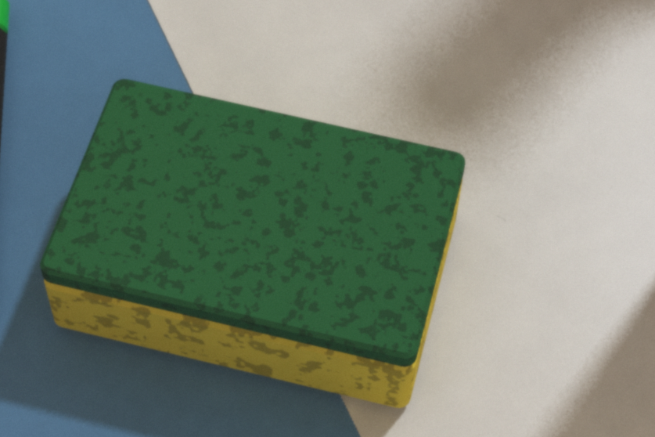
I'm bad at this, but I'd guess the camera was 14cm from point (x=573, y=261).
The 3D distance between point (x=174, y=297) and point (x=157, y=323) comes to 1.3cm.
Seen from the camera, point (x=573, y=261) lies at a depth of 39.7cm.
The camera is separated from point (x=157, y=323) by 36.7cm.
